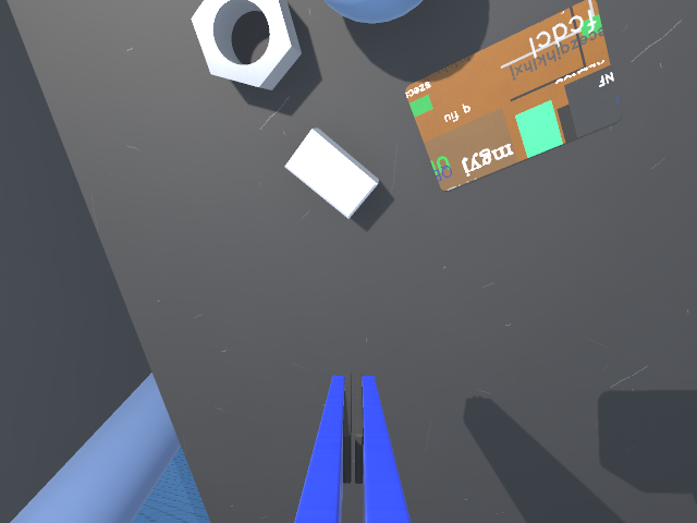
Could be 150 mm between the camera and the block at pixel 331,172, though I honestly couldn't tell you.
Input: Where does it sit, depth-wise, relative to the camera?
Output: 185 mm.
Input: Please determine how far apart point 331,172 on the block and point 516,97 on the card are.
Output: 92 mm.
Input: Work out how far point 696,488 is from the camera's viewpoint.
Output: 247 mm.
